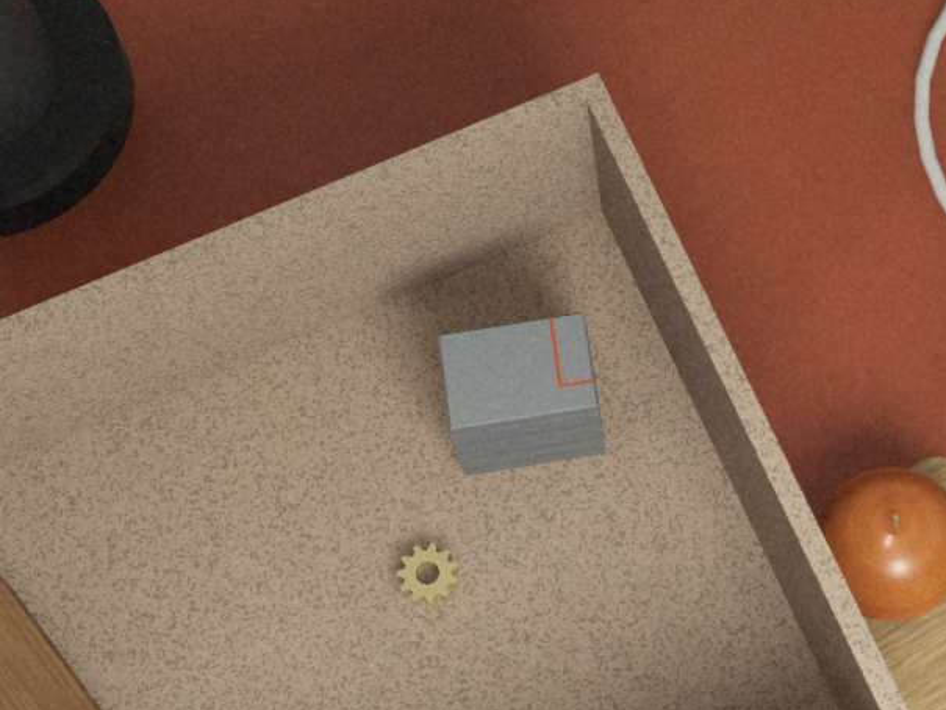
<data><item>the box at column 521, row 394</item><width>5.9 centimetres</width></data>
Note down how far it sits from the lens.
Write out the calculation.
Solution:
Physical size ≈ 5.9 cm (as stated)
Opposite edges: (447, 406), (594, 383)
Apparent size = √((594 − 447)² + (406 − 383)²) = 149 px
Focal length ≈ 2810 px
Distance from the camera = focal length × physical size ÷ apparent size = 2810 × 5.9 ÷ 149 = 111.3 cm
